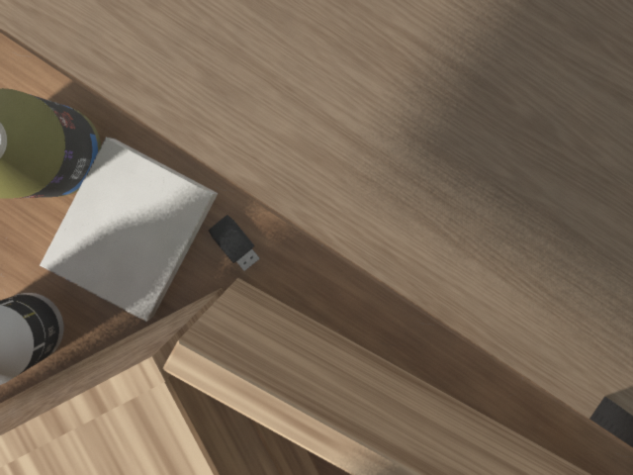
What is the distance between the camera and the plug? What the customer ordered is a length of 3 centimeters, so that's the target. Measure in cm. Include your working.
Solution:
Real span: about 3.8 cm
Opposite edges: (218, 223), (252, 264)
Span in the image = sqrt((252 - 218)^2 + (264 - 223)^2) = 53 px
Focal length: about 1210 px
Distance = focal length * real span / span in the image = 1210 * 3.8 / 53 = 86.8 cm
